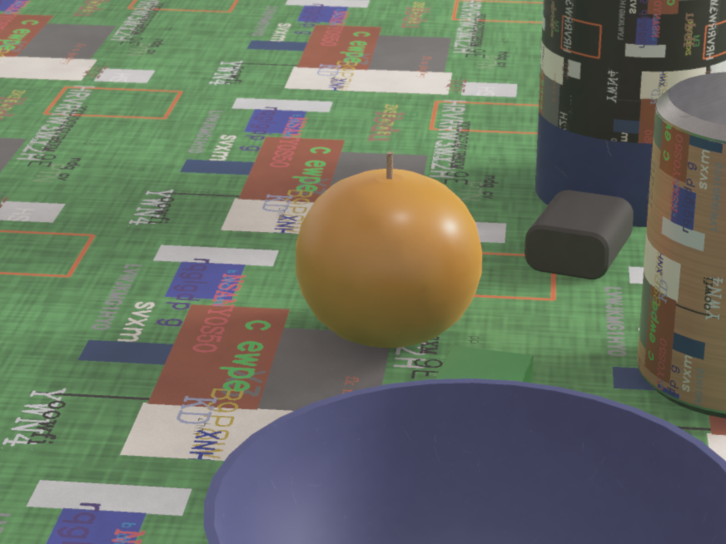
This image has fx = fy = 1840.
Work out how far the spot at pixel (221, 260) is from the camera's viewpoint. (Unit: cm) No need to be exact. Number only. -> 79
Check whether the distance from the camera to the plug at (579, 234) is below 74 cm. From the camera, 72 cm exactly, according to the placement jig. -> Yes
